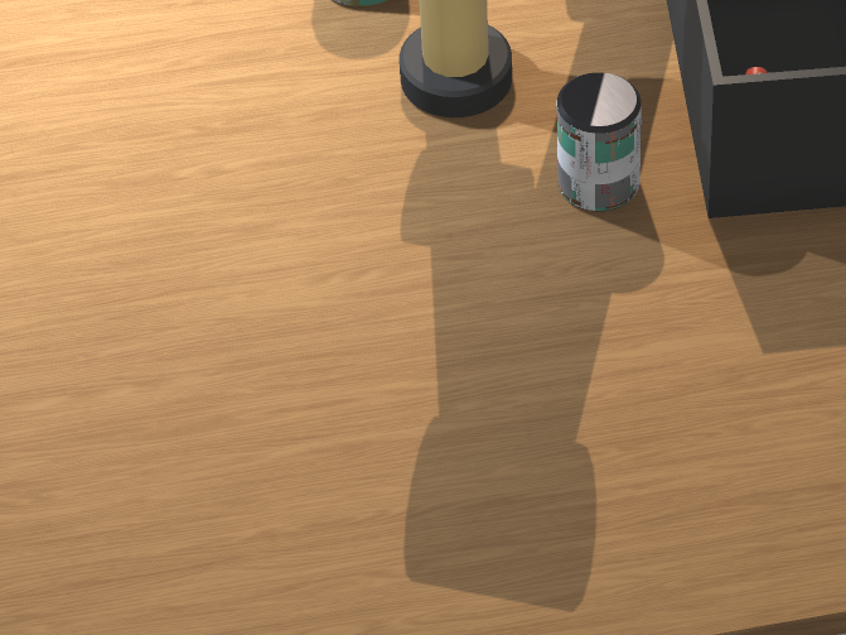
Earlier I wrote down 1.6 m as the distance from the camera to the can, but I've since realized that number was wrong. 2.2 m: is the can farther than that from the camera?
Yep
